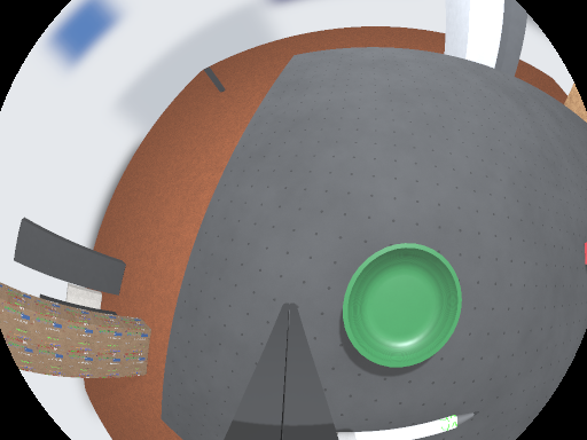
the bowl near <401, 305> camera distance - 10.4 cm
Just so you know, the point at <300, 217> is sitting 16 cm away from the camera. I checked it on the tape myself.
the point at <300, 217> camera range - 16 cm
